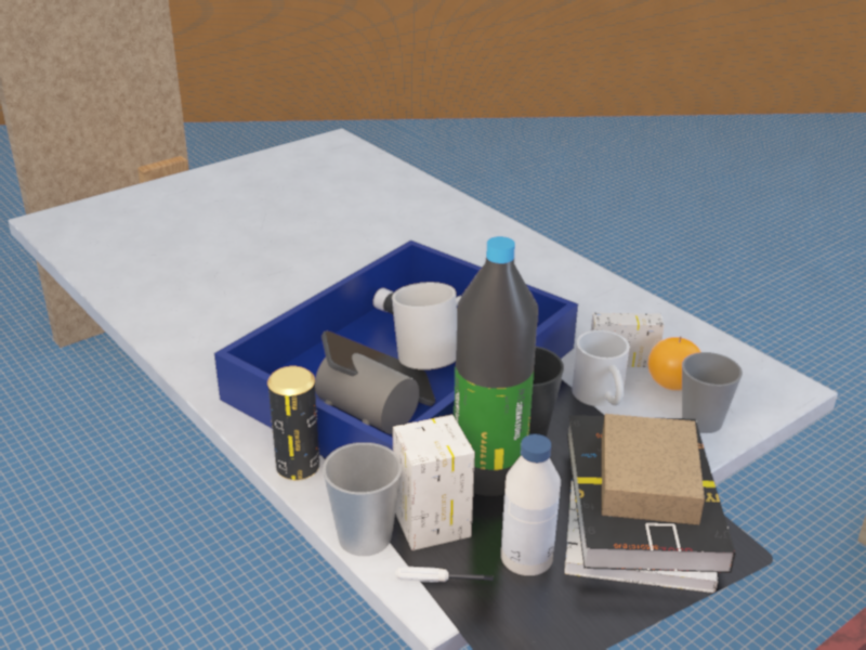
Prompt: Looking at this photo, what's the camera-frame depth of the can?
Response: 118.2 centimetres

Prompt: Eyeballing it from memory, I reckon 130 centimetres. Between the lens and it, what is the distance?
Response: 118.2 centimetres

